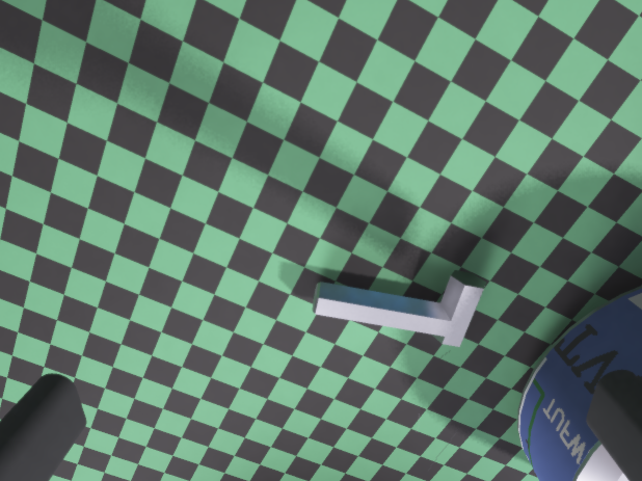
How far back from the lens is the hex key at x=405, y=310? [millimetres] The hex key at x=405, y=310 sits about 101 mm away.
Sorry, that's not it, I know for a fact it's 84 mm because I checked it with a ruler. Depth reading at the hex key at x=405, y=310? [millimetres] Using the given value, 84 mm.
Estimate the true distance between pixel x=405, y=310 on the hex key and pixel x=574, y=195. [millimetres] Straight line: 40 mm.
